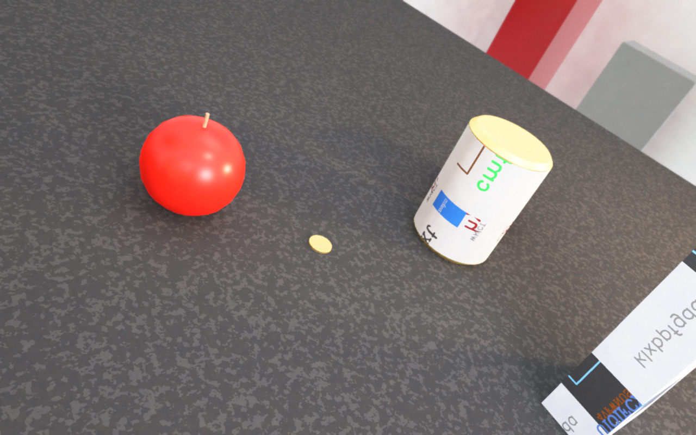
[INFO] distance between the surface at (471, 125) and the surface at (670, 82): 109.4 in
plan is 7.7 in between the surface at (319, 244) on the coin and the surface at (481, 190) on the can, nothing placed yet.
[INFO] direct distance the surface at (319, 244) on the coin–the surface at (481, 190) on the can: 5.2 in
